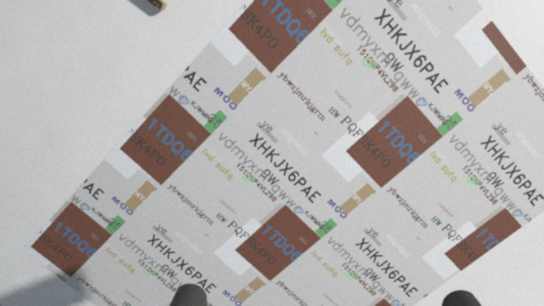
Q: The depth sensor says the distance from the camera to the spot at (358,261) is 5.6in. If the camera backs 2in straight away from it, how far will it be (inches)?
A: 7.6in.
